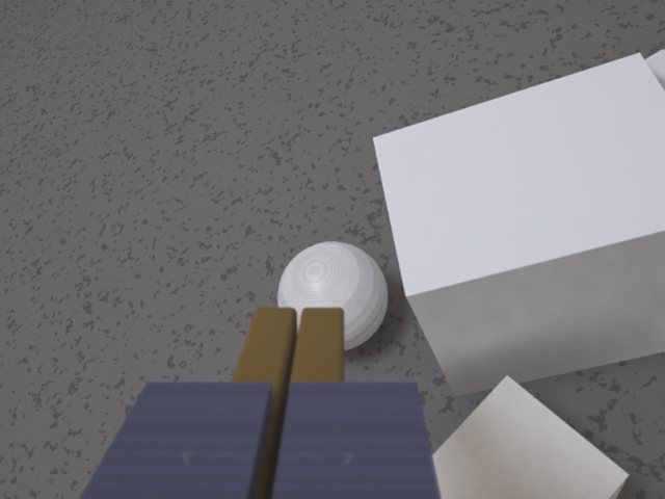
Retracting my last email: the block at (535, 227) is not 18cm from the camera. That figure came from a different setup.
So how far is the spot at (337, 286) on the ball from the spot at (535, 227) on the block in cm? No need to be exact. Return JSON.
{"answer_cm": 9}

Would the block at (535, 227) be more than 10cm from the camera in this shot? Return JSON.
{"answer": true}

